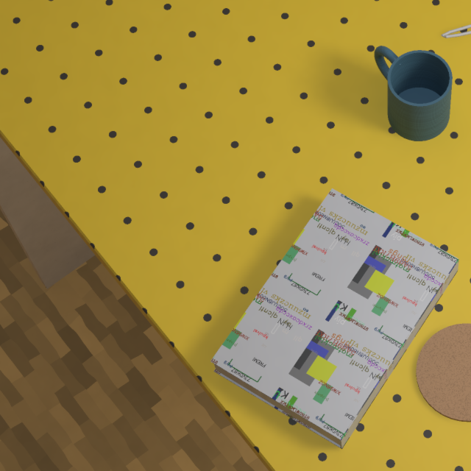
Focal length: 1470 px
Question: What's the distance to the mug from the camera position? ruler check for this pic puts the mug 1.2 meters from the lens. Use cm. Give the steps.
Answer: Depth = 120.0 cm (from the question)
So the depth is 120.0 cm.
